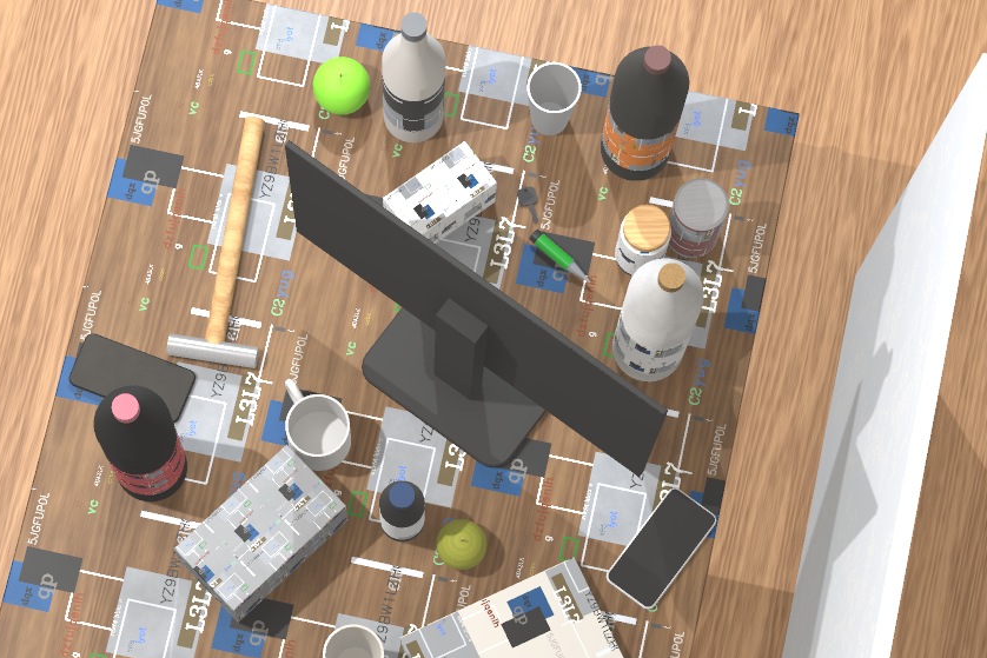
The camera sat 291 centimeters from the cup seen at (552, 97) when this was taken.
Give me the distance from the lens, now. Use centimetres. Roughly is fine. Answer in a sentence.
I'll go with the given 291 centimeters.

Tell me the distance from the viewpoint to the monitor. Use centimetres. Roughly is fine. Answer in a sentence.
It's 262 centimeters away.

